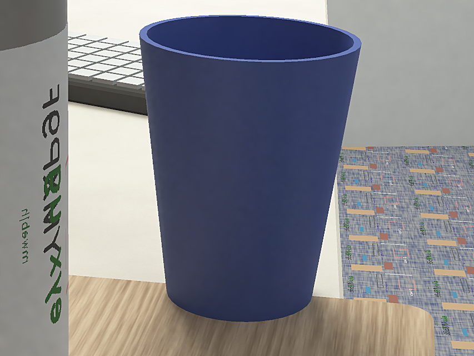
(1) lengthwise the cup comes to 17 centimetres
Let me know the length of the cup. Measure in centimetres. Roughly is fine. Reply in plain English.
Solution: It's 17 centimetres long.
